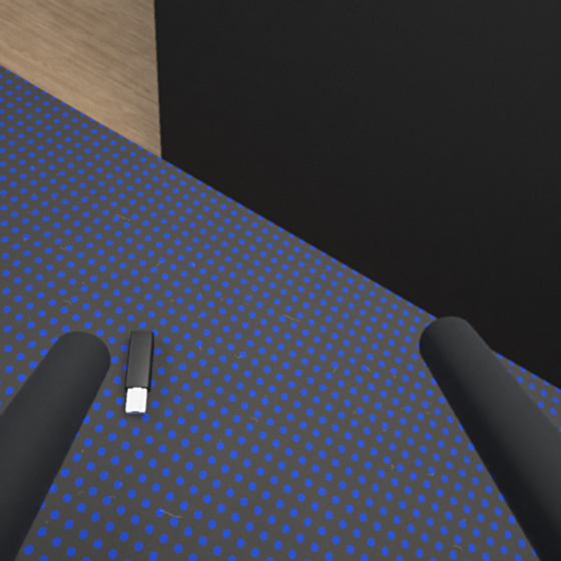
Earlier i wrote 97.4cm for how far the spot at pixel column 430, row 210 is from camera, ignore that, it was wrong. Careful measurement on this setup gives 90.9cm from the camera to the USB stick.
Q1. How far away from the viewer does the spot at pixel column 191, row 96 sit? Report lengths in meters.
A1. 0.853

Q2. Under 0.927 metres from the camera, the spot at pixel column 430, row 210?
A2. Yes

